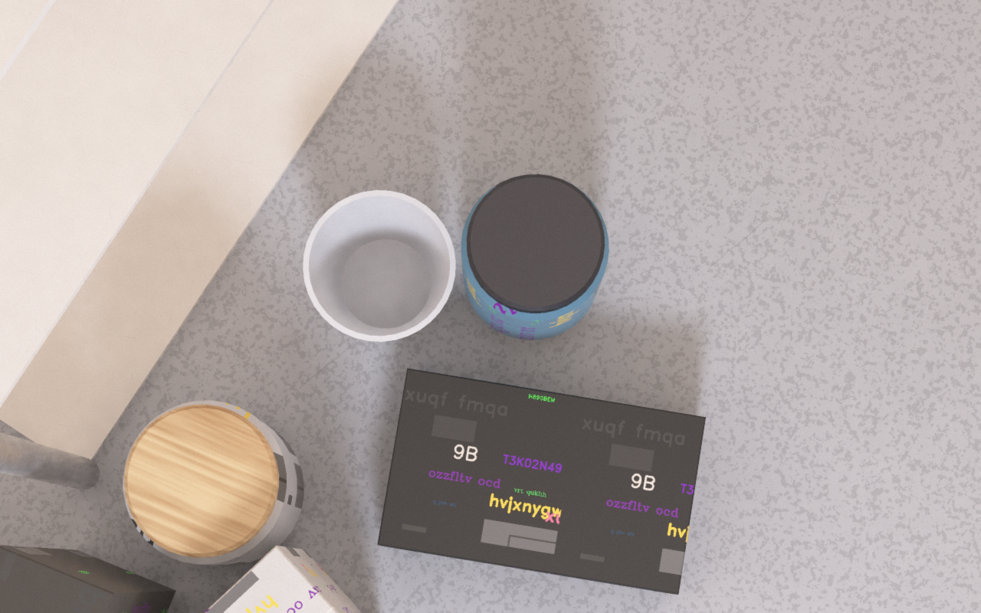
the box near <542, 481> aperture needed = 9.5 cm.
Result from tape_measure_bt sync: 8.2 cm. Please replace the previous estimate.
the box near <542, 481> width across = 8.2 cm.
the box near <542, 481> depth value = 108.1 cm.
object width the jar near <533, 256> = 6.6 cm.
